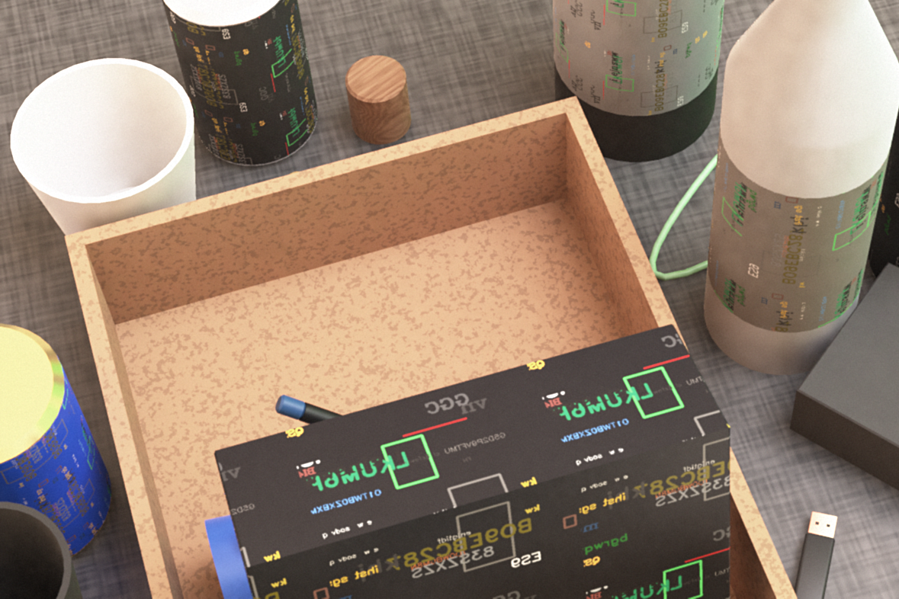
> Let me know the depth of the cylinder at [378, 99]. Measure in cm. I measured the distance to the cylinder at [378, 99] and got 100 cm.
100 cm
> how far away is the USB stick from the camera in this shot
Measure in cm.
88.7 cm
